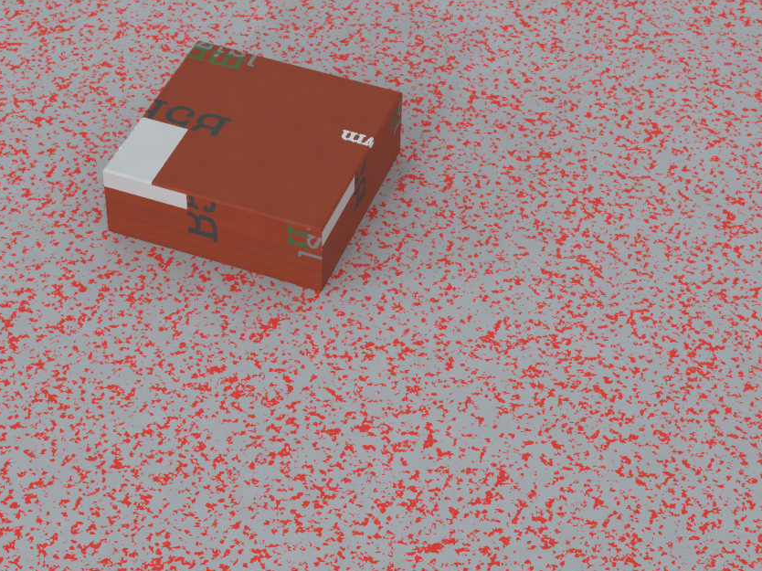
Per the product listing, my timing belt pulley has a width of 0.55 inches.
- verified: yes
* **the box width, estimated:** 3.4 inches.
